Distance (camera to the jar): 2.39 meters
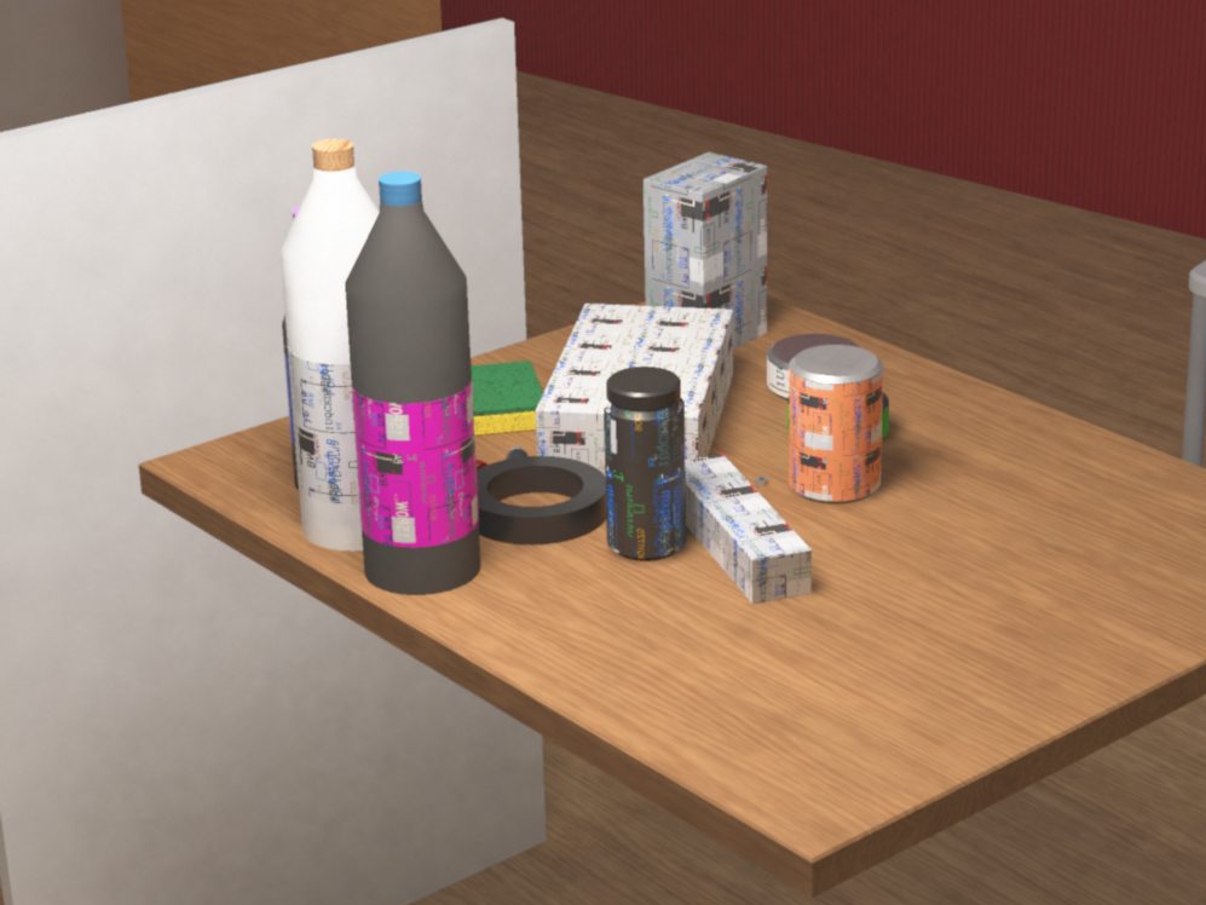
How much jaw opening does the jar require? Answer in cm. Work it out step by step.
Distance from the camera ~ 239.0 cm (given)
Edge pixels: (604, 464), (685, 462)
Size in the image = sqrt((685 - 604)**2 + (464 - 462)**2) = 81 px
Focal length ~ 2760 px
Real size = distance from the camera * size in the image / focal length = 239.0 * 81 / 2760 = 7.0 cm
